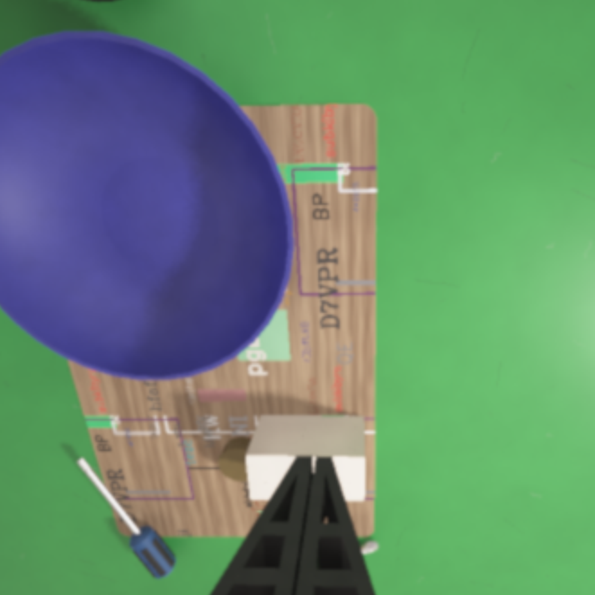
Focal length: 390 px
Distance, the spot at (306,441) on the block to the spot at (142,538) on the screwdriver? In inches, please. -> 7.2 inches.
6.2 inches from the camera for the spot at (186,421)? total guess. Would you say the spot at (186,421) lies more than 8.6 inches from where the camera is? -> Yes.
